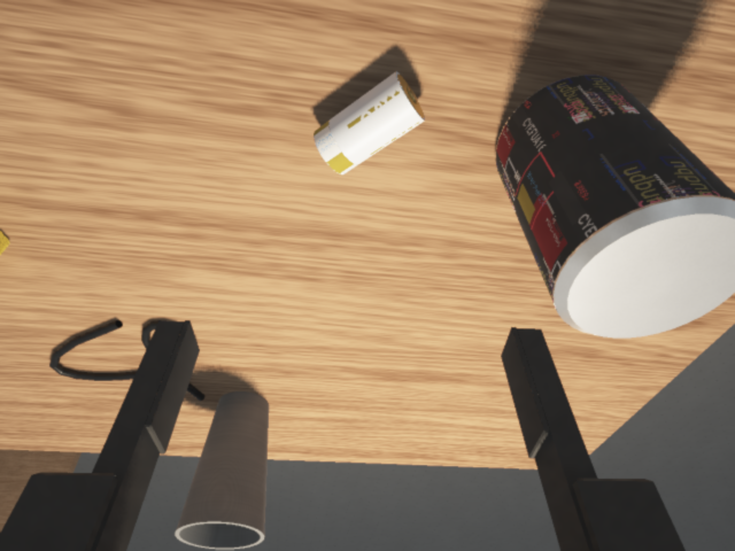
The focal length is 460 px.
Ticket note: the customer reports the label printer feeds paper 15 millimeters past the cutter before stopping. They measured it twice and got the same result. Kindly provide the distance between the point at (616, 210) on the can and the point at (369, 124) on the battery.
roughly 113 millimeters
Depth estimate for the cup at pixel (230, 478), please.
I'd estimate 359 millimeters.
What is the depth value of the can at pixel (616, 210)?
It's 160 millimeters away.
